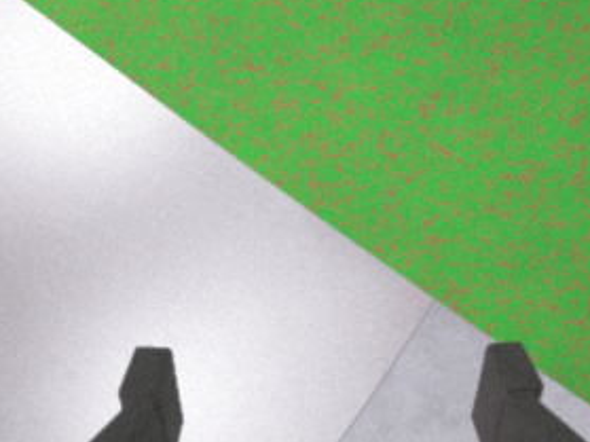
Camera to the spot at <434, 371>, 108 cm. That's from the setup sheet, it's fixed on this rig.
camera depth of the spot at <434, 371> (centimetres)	108
